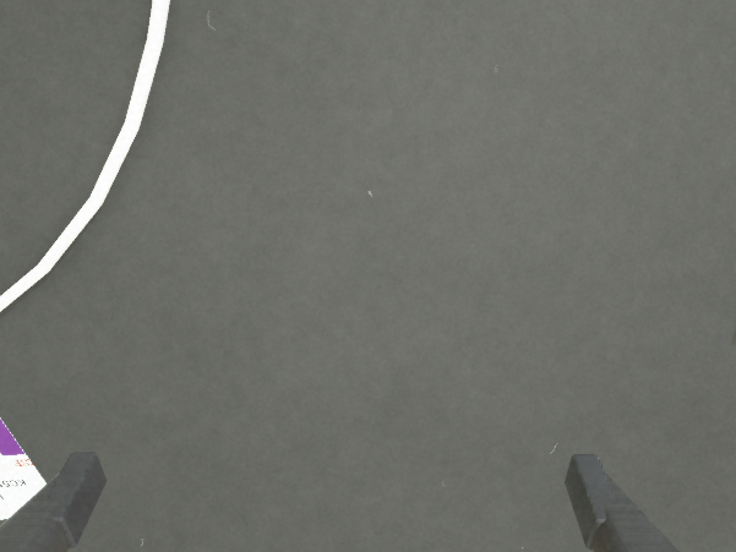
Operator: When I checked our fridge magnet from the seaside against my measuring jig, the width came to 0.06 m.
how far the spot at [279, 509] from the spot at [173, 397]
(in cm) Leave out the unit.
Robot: 8.9
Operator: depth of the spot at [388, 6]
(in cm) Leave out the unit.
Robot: 16.1
